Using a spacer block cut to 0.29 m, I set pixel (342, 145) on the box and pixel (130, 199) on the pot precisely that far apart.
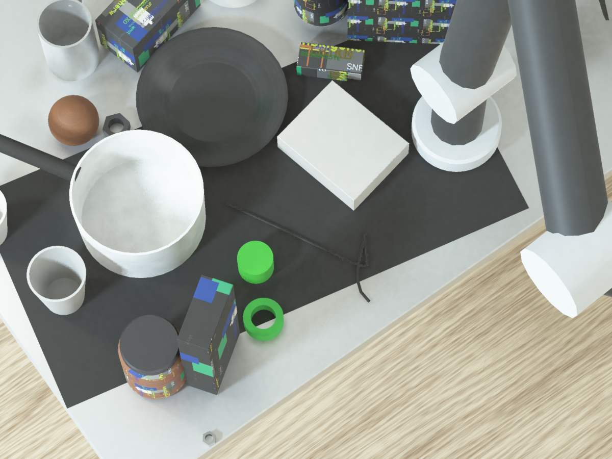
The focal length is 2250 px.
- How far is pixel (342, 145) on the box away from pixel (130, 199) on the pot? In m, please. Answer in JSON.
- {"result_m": 0.29}
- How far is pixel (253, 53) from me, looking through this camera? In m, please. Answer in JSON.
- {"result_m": 3.04}
